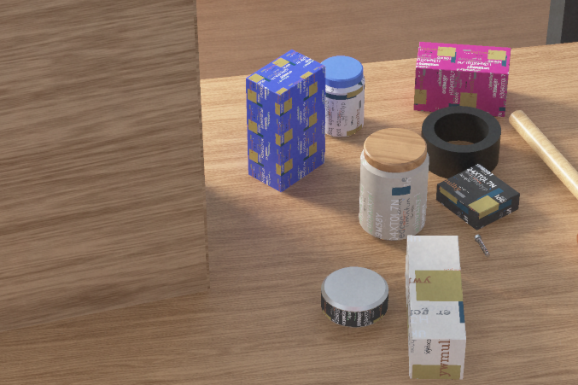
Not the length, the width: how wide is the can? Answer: approx. 0.08 m
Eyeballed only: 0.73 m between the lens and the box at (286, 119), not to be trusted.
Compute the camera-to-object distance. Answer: approx. 2.31 m
